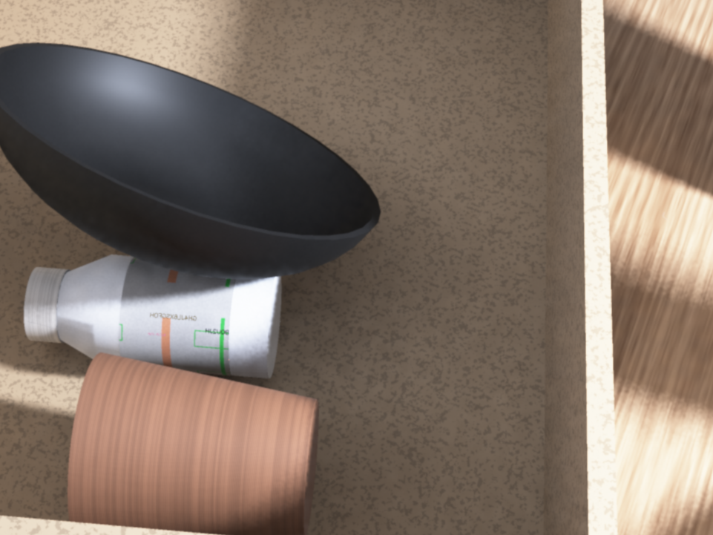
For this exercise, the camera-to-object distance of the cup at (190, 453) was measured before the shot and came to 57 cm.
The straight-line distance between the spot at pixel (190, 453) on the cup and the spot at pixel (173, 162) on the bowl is 19.9 cm.
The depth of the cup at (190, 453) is 57 cm.
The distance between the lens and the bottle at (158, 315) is 64.3 cm.
